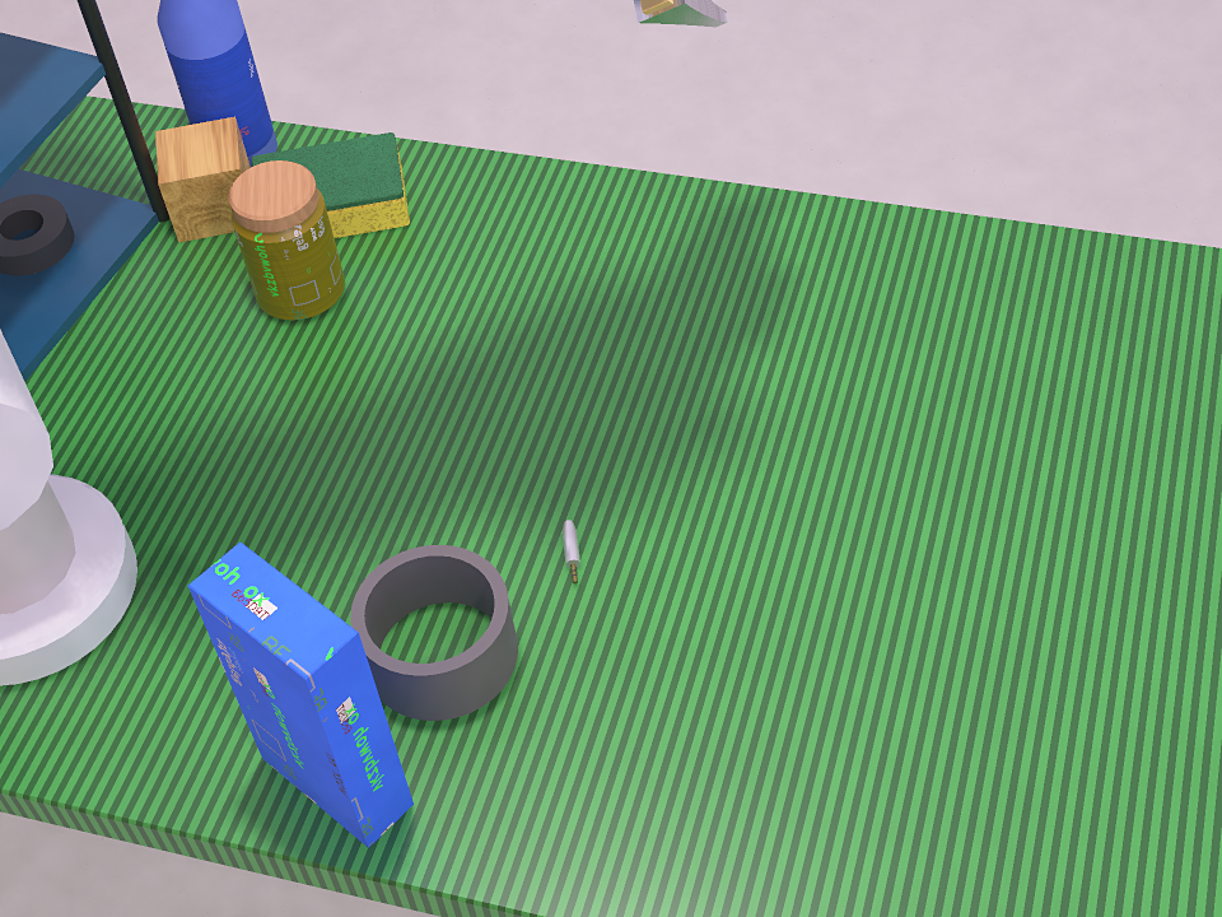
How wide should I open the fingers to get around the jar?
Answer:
Around 6.1 cm across.
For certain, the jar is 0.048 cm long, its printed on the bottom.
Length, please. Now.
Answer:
About 11 cm, going by the photo. Is 0.048 cm a typo?
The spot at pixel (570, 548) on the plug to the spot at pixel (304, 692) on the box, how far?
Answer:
That's roughly 26.7 cm.
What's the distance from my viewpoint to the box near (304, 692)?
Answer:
I'd estimate 92.1 cm.
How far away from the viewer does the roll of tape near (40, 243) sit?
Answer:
It's 133.7 cm away.
